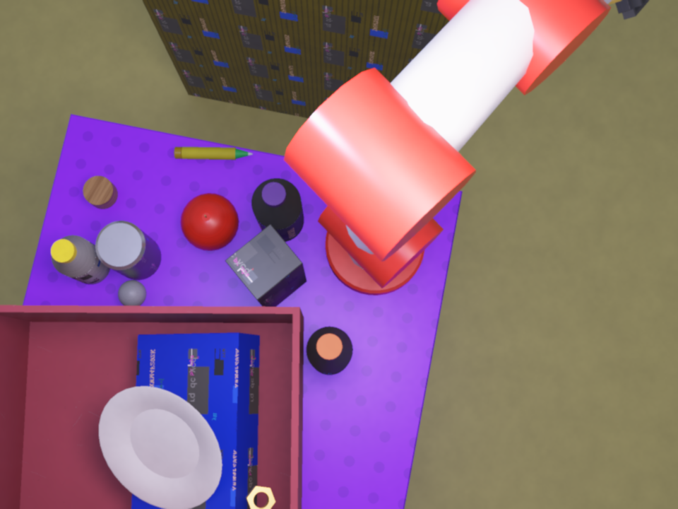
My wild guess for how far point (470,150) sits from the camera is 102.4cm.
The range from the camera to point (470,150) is 213cm.
